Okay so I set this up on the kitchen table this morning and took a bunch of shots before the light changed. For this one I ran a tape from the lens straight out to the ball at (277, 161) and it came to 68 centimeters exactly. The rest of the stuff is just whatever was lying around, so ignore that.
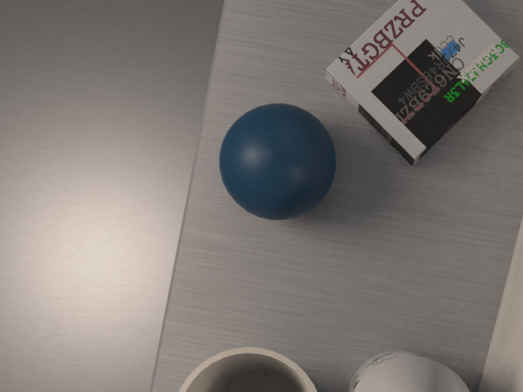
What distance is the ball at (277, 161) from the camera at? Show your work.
Depth = 68.0 cm (given)
So the depth is 68.0 cm.
